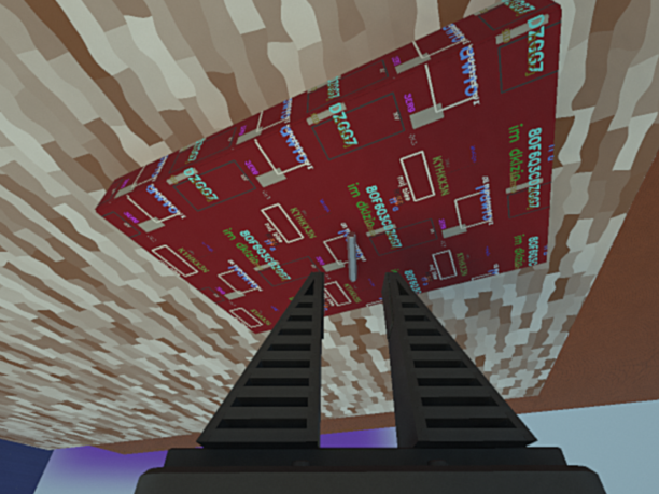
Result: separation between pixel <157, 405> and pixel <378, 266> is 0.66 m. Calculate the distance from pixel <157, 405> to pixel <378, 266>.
I get 0.66 m.
